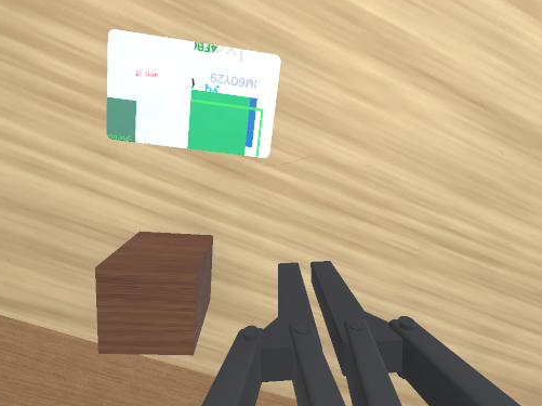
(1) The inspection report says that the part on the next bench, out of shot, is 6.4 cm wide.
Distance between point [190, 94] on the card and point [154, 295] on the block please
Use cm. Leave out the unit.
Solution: 9.7
